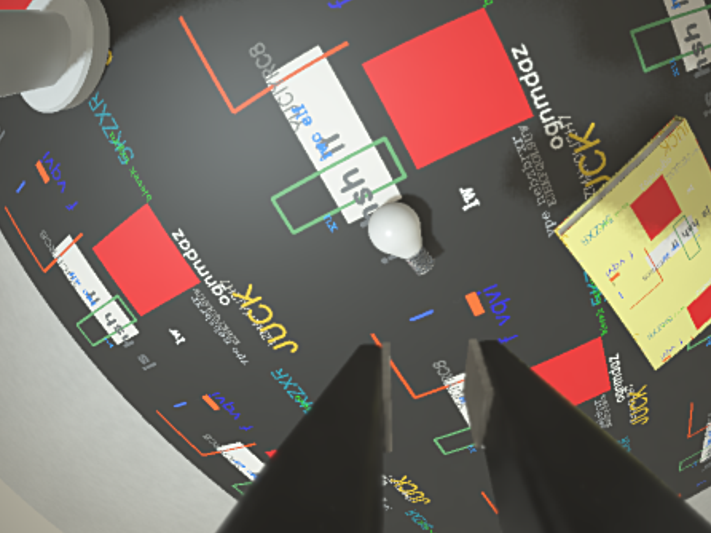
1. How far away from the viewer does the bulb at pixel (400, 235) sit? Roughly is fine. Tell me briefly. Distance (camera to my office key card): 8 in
8 in, roughly.
